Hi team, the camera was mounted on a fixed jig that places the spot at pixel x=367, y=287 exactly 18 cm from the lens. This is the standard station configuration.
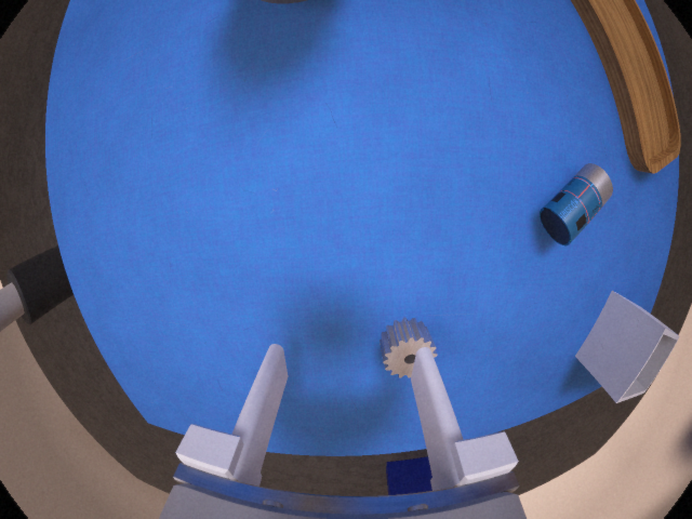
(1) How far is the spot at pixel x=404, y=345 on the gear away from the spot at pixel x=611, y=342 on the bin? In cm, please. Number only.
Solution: 26.3
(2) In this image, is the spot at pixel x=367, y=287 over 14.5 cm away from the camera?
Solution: yes
